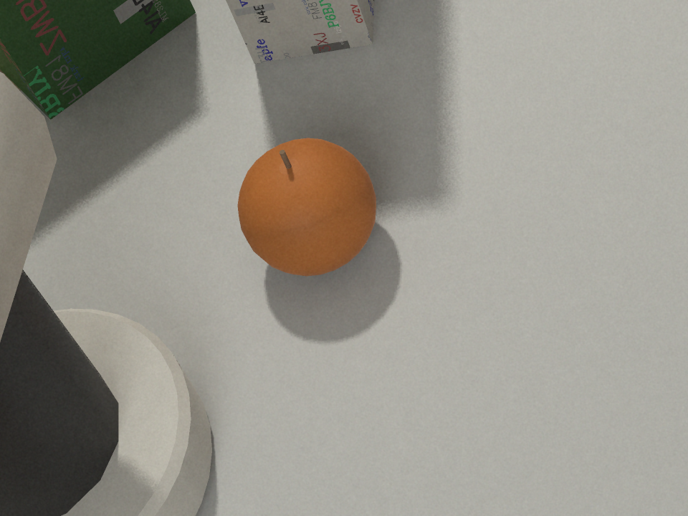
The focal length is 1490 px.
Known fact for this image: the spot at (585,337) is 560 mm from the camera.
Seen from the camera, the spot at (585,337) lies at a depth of 560 mm.
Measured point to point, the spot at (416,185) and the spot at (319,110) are 68 mm apart.
